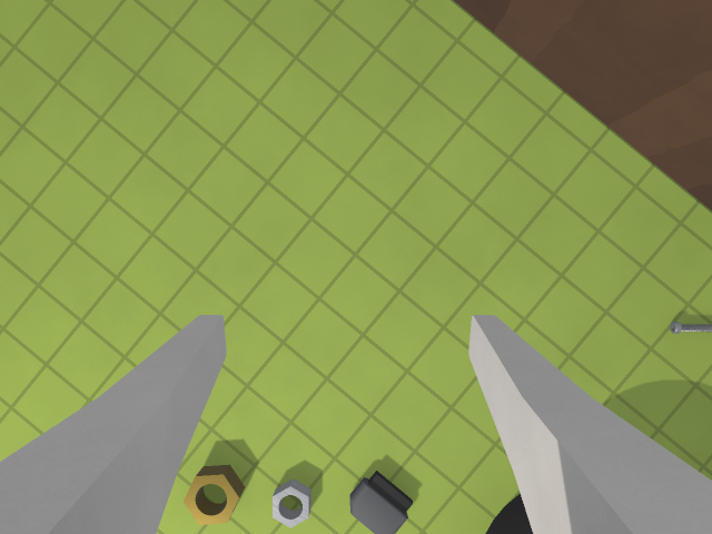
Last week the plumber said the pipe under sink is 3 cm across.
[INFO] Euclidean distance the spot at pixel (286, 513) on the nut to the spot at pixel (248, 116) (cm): 22
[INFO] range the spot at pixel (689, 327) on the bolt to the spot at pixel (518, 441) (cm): 21
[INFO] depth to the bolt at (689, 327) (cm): 28
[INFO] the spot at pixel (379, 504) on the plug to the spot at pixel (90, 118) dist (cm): 26
